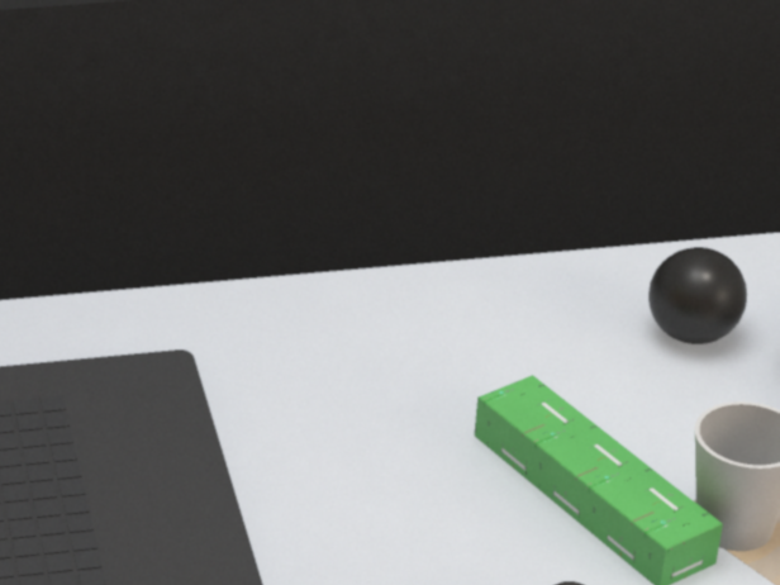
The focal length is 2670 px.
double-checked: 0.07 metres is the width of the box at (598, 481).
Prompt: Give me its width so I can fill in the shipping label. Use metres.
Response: 0.07 metres

